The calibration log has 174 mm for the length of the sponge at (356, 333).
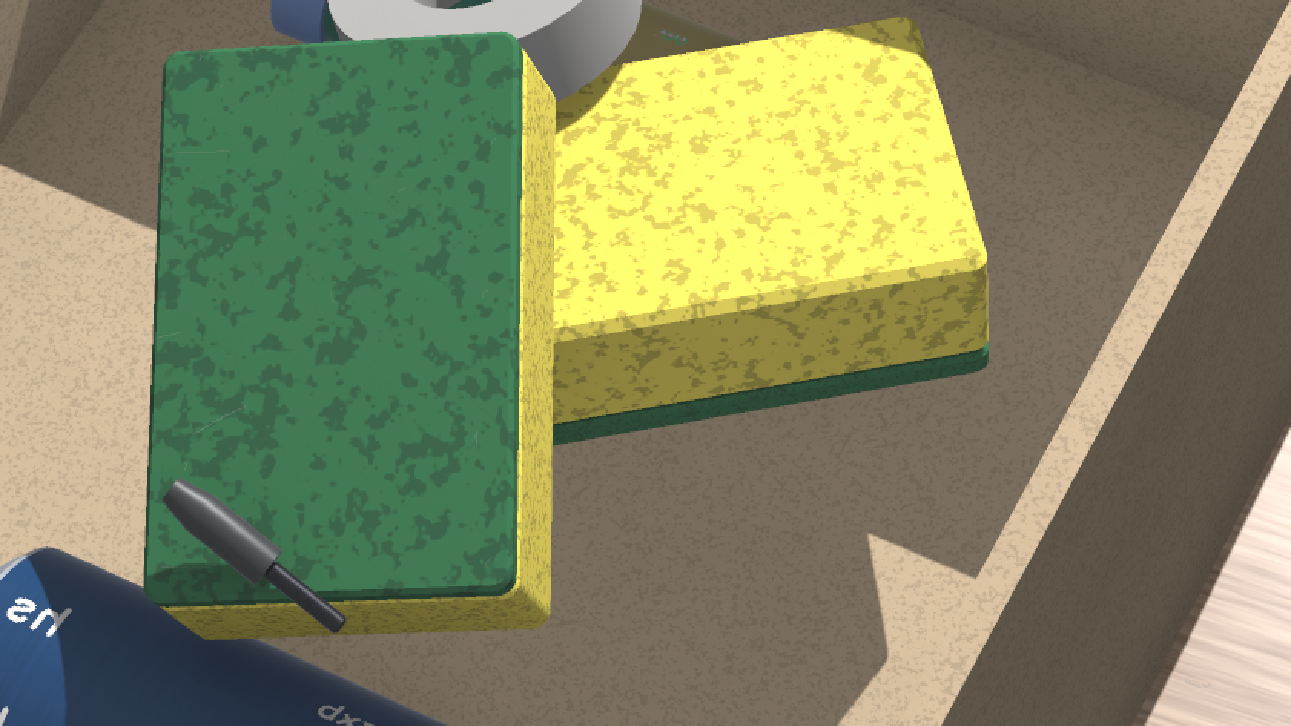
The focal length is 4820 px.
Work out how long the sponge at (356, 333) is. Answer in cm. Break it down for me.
Physical span = 17.4 cm (your figure)
So the length is 17.4 cm.
